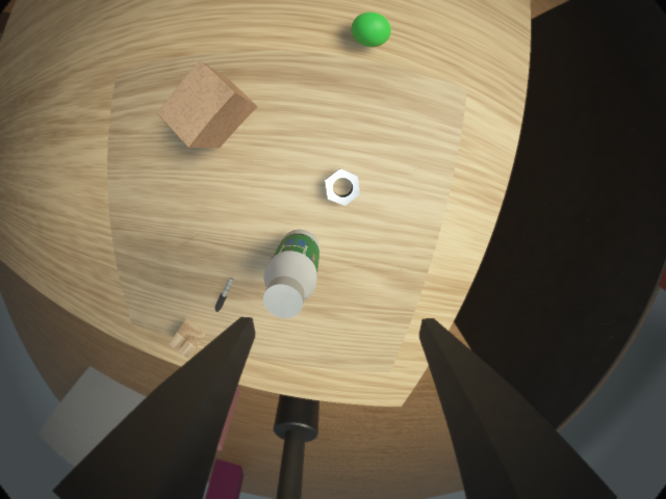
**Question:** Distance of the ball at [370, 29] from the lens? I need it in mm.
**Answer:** The camera is 170 millimeters from the ball at [370, 29].

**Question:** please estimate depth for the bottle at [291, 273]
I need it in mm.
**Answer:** Its depth is about 193 millimeters.

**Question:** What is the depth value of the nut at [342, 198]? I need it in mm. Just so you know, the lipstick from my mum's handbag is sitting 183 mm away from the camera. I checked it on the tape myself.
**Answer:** Looks like 248 millimeters.

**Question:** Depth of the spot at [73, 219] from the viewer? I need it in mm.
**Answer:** Roughly 267 millimeters from the viewpoint.

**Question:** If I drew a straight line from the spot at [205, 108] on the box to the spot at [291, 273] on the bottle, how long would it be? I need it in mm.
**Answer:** approx 155 millimeters

